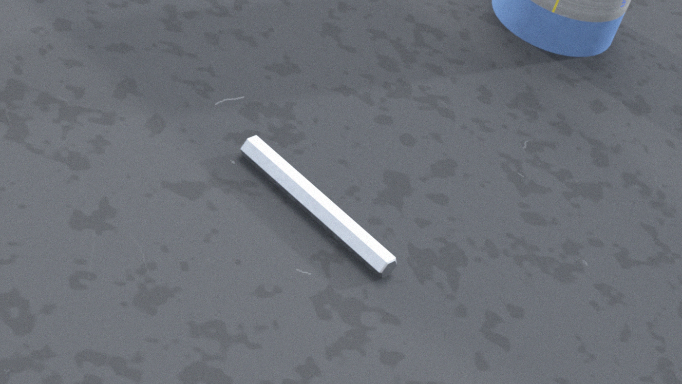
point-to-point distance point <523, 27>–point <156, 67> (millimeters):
140
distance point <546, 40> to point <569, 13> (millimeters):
13
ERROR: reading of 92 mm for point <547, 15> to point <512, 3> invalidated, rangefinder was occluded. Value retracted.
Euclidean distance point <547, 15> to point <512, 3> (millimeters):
14
